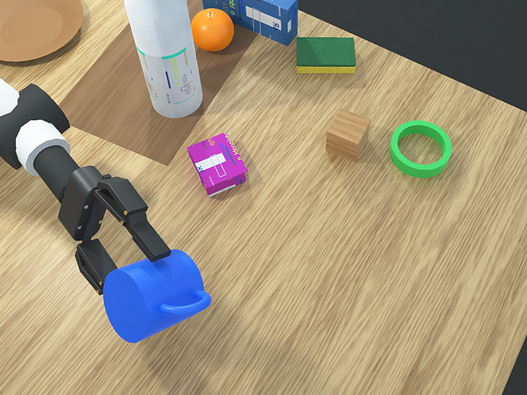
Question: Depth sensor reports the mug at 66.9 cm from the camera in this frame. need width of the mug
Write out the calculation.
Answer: Depth = 66.9 cm, as given
Endpoints: (138, 261), (168, 327)
Apparent size = sqrt((168 - 138)^2 + (327 - 261)^2) = 72 px
Focal length: about 630 px
Actual size = depth * apparent size / focal length = 66.9 * 72 / 630 = 7.6 cm
